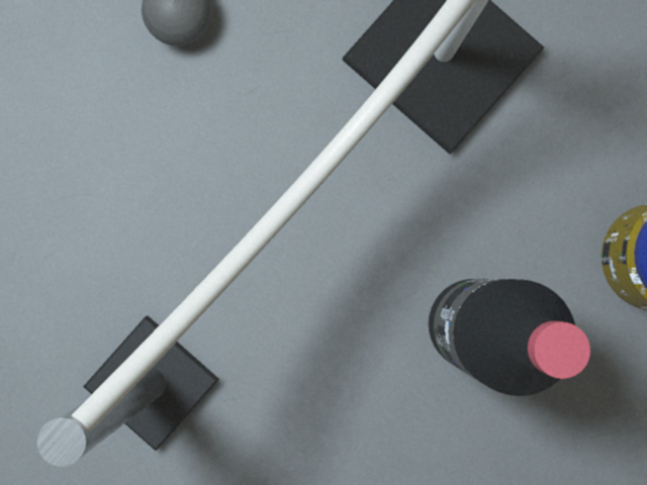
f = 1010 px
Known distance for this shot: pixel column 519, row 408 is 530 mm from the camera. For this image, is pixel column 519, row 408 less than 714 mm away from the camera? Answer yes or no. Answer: Yes.
